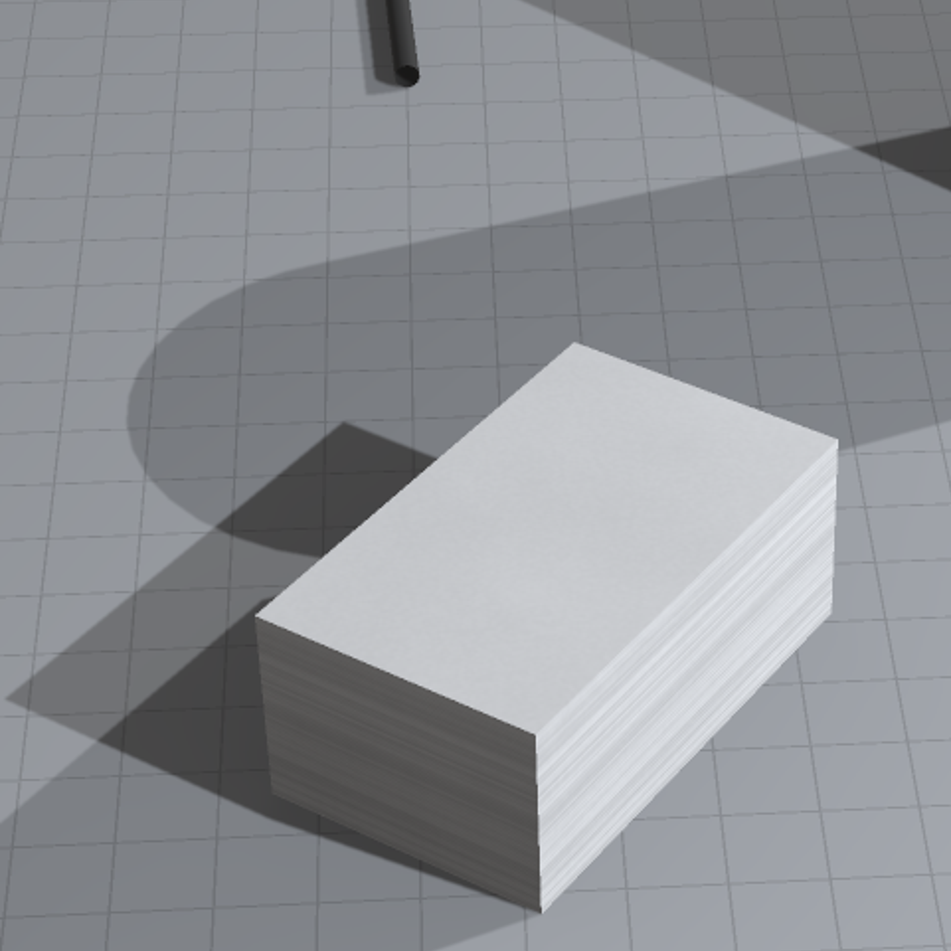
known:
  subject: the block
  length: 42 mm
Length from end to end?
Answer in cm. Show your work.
True span ≈ 4.2 cm (as stated)
So the length is 4.2 cm.
